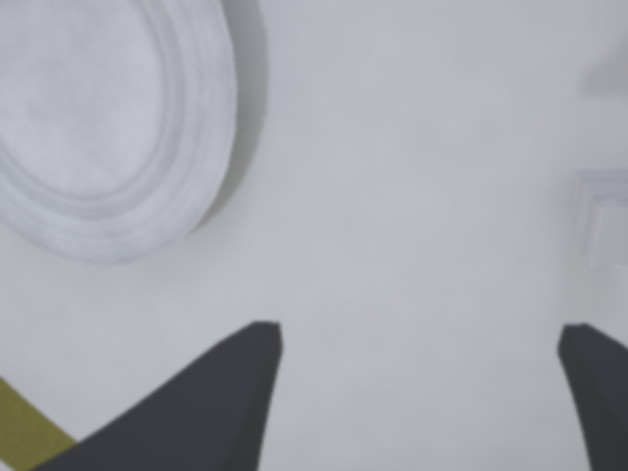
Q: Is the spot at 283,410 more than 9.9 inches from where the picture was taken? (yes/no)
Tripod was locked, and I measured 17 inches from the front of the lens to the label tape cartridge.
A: yes
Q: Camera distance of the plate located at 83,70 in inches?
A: 9.4 inches
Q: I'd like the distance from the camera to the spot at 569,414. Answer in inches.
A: 13.2 inches
